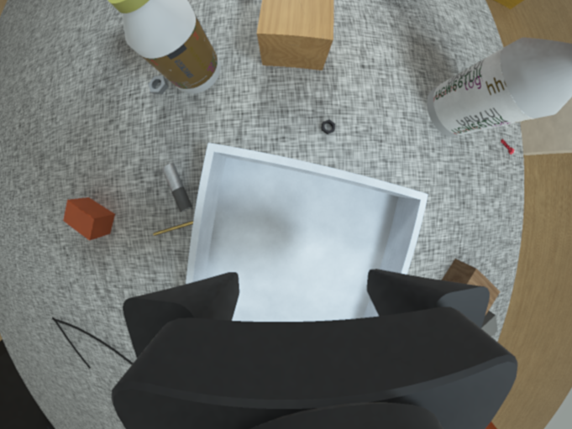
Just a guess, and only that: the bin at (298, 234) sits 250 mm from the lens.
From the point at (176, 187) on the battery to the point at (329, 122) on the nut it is 166 mm.
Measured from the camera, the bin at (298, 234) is 252 mm away.
